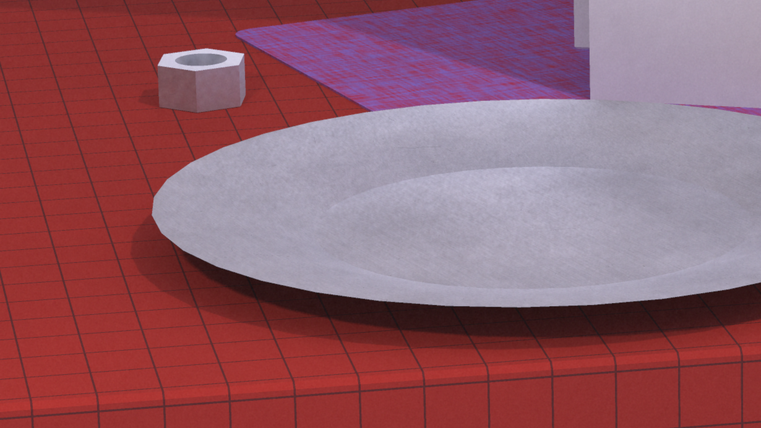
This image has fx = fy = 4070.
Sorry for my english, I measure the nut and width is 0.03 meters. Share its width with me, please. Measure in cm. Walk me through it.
True span = 3.0 cm (given)
No estimate is needed, so the answer is 3.0 cm.
